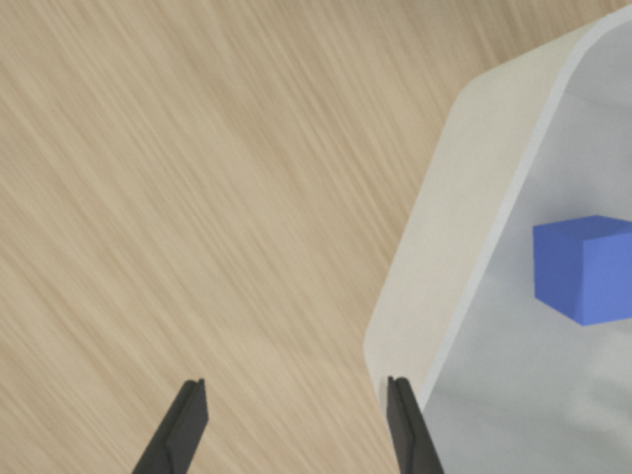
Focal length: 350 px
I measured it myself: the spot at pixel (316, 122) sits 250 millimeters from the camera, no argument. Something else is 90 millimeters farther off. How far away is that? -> 340 millimeters.
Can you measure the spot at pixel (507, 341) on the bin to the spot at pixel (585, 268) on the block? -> 94 millimeters.
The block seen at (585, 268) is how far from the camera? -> 226 millimeters.
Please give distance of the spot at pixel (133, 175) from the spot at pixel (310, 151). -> 129 millimeters.
